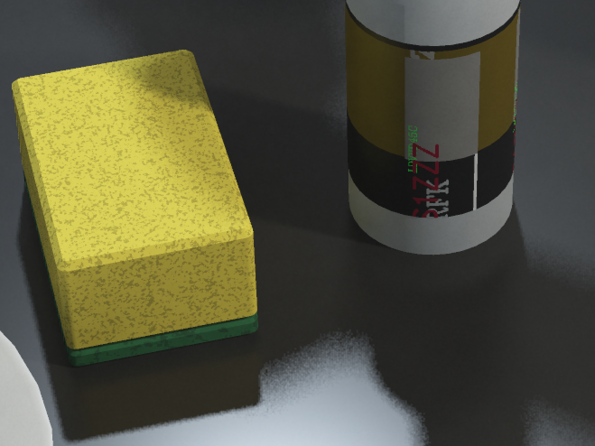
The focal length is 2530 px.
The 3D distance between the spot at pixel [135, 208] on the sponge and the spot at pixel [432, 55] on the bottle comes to 9 centimetres.
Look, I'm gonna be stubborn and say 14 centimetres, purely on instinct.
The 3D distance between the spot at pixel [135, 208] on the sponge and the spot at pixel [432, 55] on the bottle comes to 9 centimetres.
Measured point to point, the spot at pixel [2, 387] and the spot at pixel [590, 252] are 18 centimetres apart.
